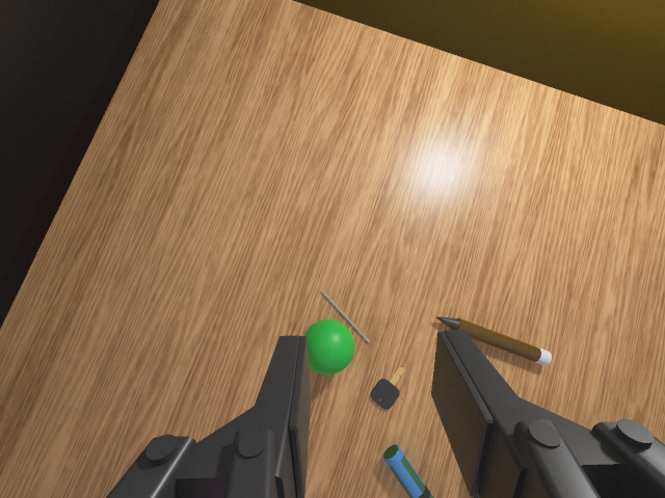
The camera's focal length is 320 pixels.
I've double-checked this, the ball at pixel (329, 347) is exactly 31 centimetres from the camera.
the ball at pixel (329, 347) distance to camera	31 centimetres
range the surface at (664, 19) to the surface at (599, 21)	6.4 centimetres
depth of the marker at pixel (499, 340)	35.7 centimetres
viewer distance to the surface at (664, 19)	37.8 centimetres
